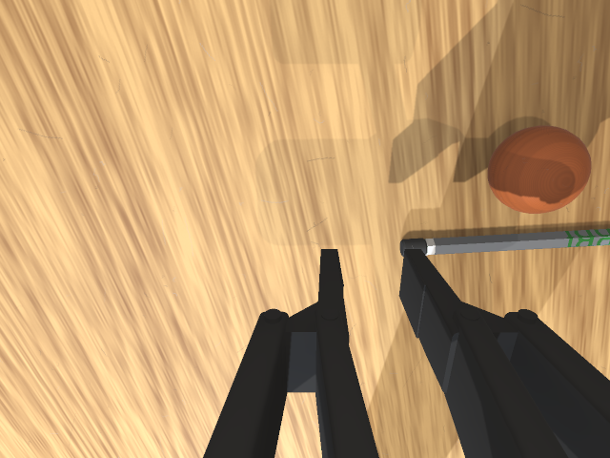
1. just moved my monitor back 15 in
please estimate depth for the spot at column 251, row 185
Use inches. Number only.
7.3
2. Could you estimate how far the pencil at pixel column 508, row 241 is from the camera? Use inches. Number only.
7.5
